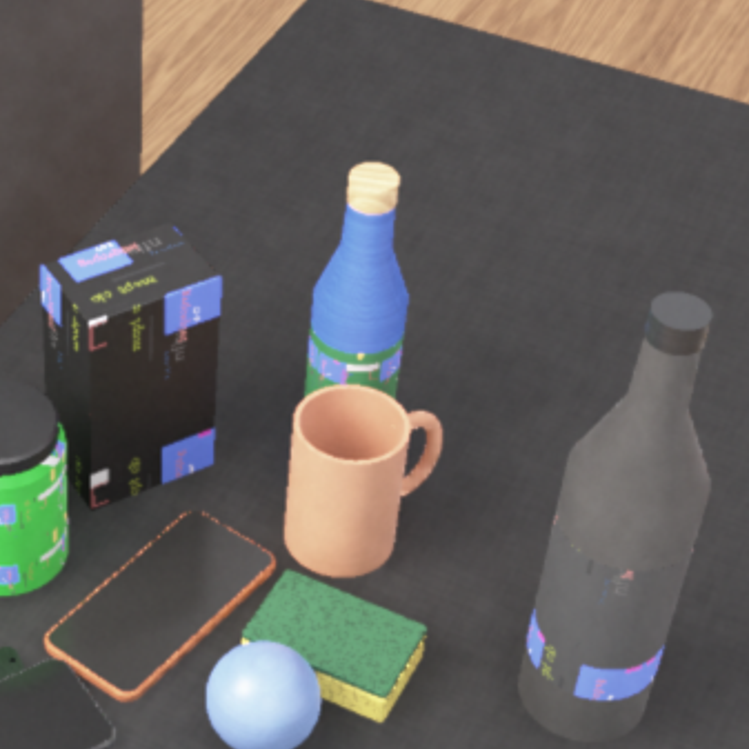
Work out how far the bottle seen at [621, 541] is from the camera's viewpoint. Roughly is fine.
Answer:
About 101 cm.
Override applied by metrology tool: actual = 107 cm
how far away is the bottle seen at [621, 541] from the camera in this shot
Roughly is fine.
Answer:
No need to estimate: it's 107 cm.
